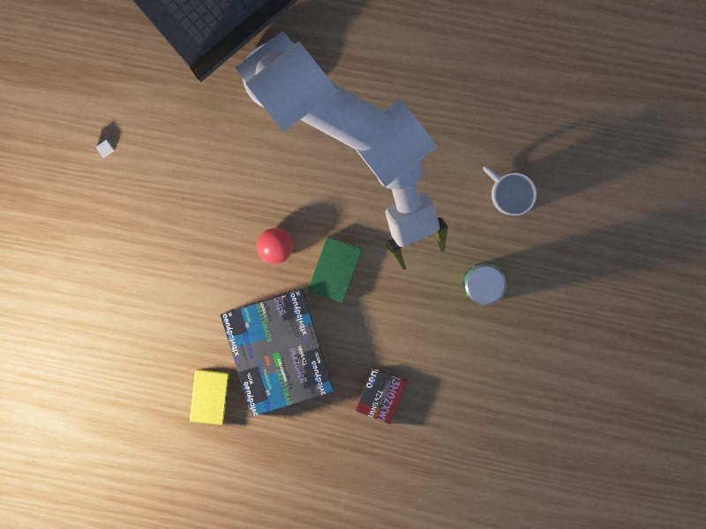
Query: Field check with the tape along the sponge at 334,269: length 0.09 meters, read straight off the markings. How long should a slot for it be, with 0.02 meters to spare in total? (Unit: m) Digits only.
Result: 0.11
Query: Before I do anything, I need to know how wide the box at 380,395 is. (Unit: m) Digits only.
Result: 0.06
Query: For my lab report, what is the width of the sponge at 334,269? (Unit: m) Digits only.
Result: 0.06
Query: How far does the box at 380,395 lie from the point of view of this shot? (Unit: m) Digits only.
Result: 4.08
